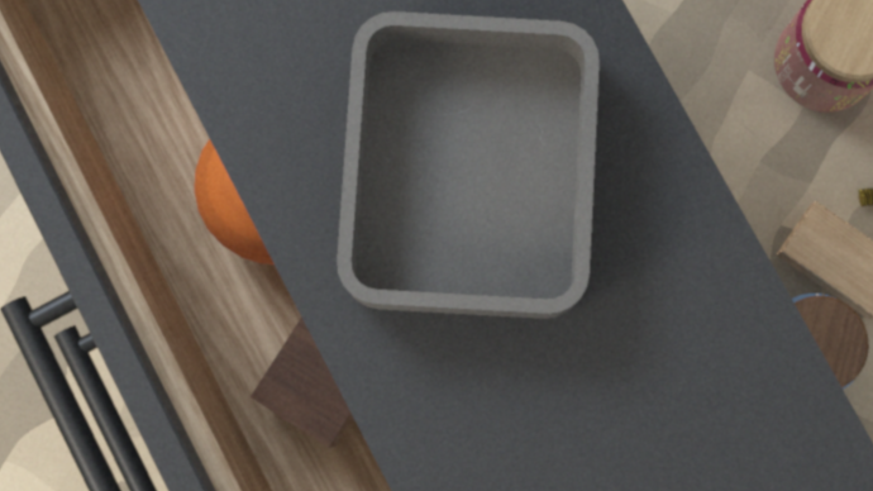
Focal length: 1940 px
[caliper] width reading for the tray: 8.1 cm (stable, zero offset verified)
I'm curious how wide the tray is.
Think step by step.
Physical size ~ 8.1 cm (from the question)
So the width is 8.1 cm.
